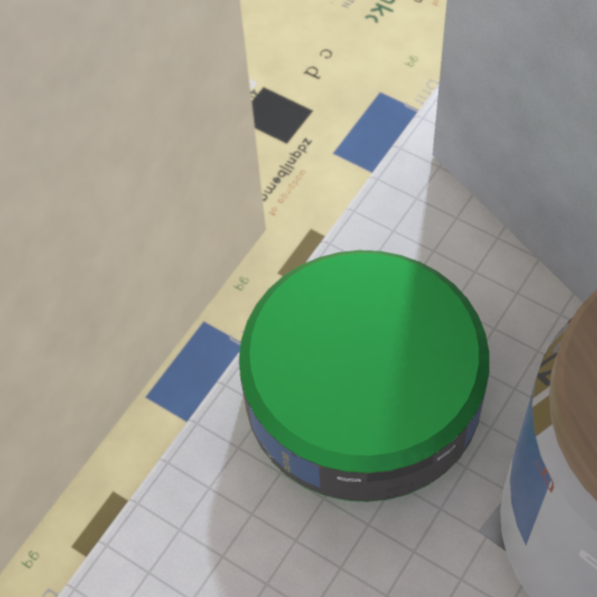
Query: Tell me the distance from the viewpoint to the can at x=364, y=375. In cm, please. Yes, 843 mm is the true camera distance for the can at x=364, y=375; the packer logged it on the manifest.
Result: 84.3 cm.
